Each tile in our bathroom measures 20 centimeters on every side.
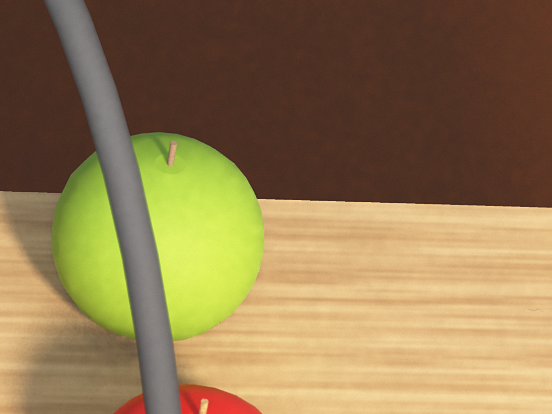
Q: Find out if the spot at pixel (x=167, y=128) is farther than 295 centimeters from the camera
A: No
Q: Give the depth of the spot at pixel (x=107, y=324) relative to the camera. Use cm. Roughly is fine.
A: Close to 105 centimeters.
